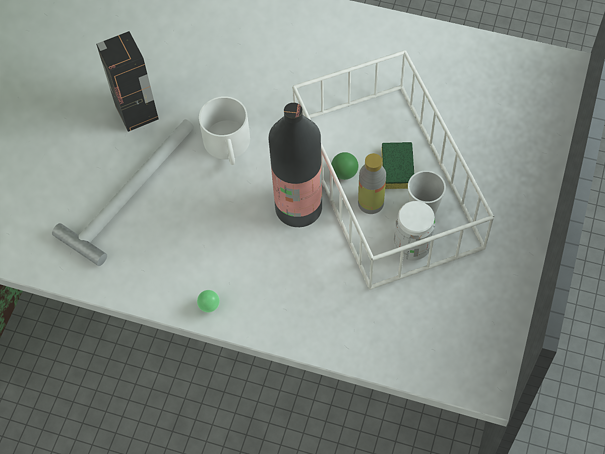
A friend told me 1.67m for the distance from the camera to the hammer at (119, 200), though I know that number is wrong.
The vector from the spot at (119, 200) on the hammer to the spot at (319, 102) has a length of 0.44m.
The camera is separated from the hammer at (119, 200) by 1.98m.
